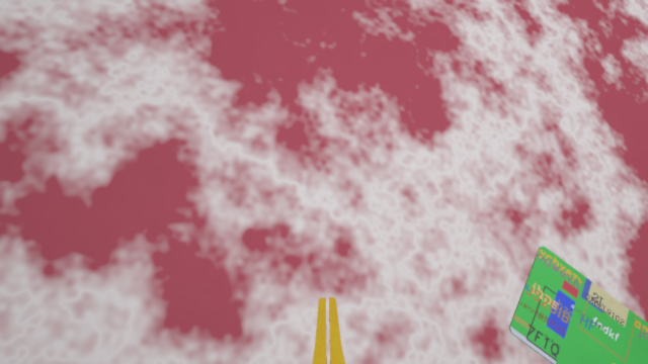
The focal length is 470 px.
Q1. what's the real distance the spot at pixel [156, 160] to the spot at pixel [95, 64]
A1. roughly 5.4 cm

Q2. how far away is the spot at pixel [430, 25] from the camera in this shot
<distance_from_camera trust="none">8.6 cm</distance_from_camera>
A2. Estimated at 29.1 cm.

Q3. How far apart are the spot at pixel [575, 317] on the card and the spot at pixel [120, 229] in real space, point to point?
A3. About 22.5 cm apart.

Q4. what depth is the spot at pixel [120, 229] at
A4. Looks like 19.3 cm.

